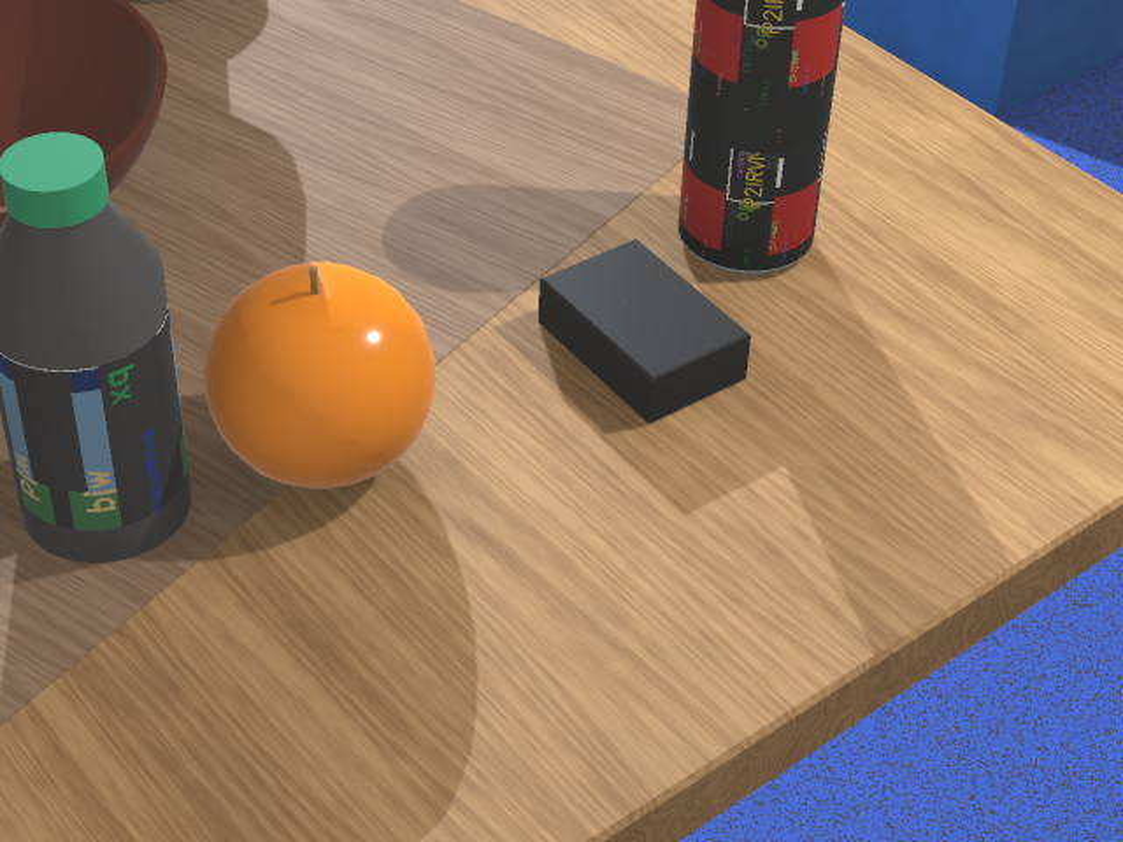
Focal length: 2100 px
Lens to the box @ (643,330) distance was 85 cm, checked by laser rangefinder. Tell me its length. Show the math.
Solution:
Depth = 85.0 cm (from the question)
Endpoints: (574, 264), (712, 392)
Apparent size = sqrt((712 - 574)**2 + (392 - 264)**2) = 188 px
Actual size = depth * apparent size / focal length = 85.0 * 188 / 2100 = 7.6 cm
